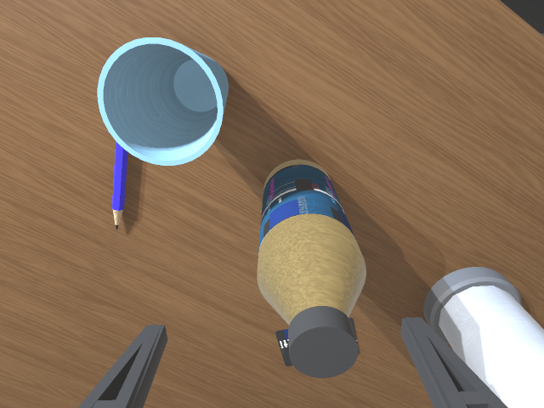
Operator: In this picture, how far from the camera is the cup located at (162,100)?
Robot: About 10.2 inches
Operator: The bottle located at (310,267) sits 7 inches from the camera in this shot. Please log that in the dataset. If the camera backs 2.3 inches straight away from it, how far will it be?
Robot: 9.3 inches
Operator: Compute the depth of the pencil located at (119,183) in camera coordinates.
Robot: About 12.2 inches
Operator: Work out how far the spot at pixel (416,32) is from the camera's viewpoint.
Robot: About 10.6 inches
